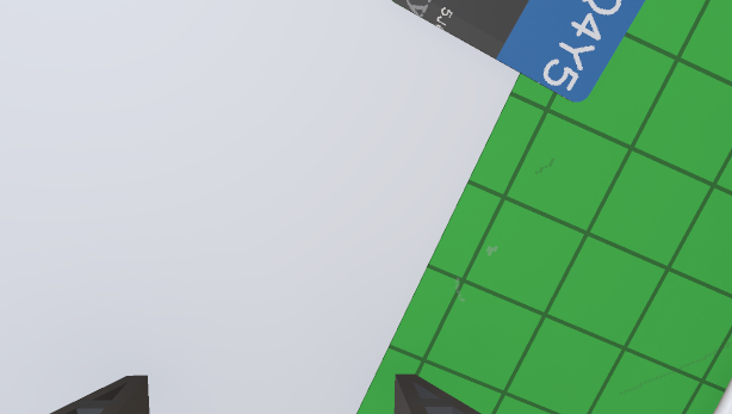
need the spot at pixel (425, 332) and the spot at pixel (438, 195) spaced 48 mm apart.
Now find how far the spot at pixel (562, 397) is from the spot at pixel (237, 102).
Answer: 112 mm
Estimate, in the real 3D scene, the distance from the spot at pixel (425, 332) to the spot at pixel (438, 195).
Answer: 35 mm
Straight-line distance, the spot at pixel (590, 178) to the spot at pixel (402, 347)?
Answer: 62 mm
